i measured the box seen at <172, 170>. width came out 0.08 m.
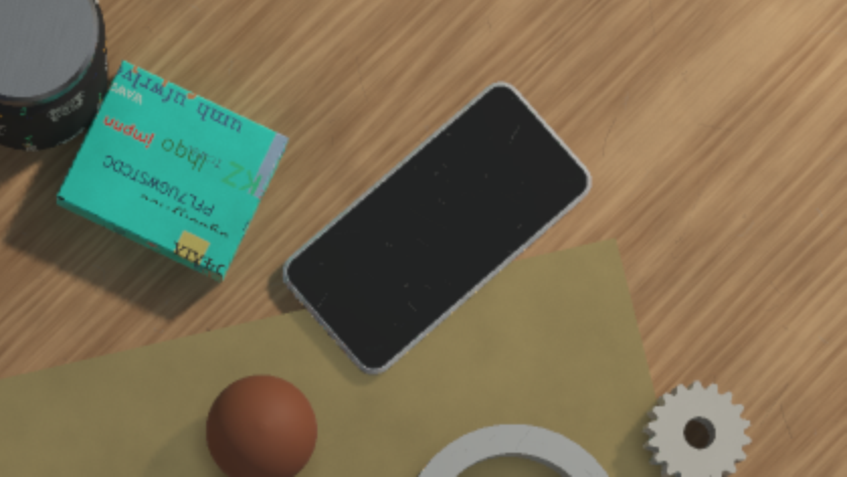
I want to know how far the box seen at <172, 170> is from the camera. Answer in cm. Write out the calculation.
Actual size = 8.0 cm (as stated)
Edges: (89, 131), (255, 210)
Size in the image = sqrt((255 - 89)^2 + (210 - 131)^2) = 184 px
Focal length: about 3770 px
Depth = focal length * actual size / size in the image = 3770 * 8.0 / 184 = 163.9 cm
